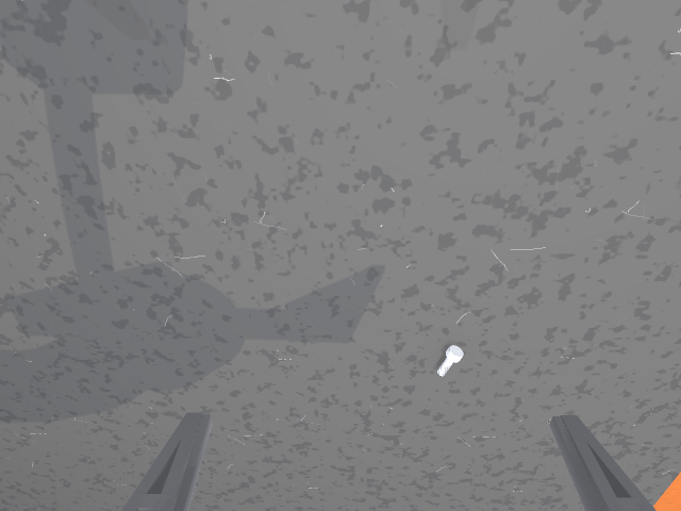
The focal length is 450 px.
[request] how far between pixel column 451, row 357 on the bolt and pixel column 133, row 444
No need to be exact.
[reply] ~0.27 metres
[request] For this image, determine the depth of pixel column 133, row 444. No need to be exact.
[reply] Roughly 0.37 metres.
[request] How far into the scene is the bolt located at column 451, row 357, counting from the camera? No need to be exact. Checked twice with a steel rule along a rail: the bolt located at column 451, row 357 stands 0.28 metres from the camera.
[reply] You said it's 0.28 metres.
